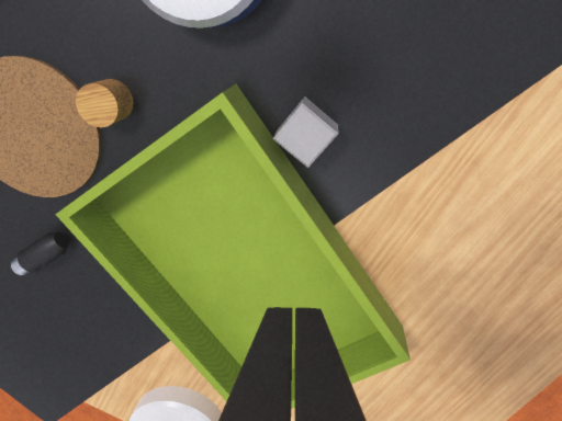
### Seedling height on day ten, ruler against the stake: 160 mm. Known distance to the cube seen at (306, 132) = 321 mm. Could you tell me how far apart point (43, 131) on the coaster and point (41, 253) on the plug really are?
Approx. 116 mm

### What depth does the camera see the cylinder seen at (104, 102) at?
Approx. 336 mm

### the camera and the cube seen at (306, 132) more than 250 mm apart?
Yes

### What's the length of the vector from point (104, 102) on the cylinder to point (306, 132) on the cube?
Approx. 160 mm

